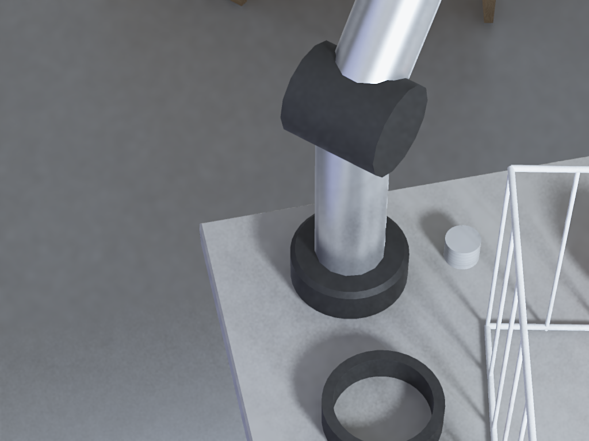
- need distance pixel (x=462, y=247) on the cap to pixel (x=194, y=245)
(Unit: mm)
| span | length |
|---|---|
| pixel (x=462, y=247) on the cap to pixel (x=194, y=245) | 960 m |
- 960 m can't be right. It looks like about 960 mm.
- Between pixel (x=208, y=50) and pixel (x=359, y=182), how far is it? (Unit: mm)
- roughly 1312 mm
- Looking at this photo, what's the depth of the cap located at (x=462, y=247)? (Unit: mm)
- roughly 1302 mm
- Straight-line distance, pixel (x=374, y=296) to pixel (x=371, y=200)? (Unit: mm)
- roughly 96 mm
